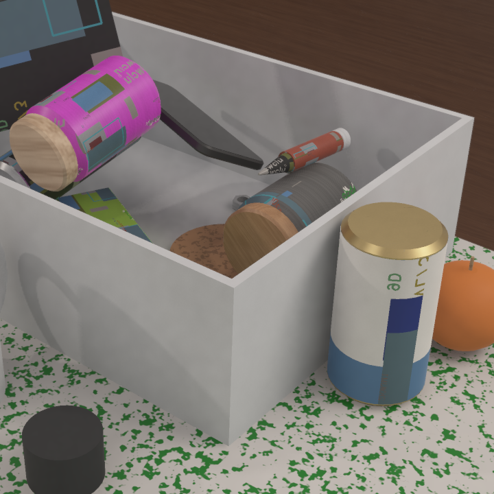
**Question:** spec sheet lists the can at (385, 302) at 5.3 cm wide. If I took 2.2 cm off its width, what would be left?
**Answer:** 3.1 cm

